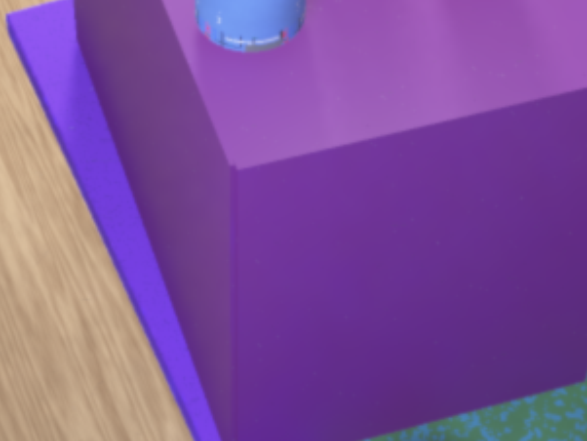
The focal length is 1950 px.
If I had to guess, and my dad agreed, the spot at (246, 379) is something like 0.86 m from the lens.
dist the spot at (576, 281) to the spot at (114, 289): 1.14 m.
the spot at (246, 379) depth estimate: 1.44 m.
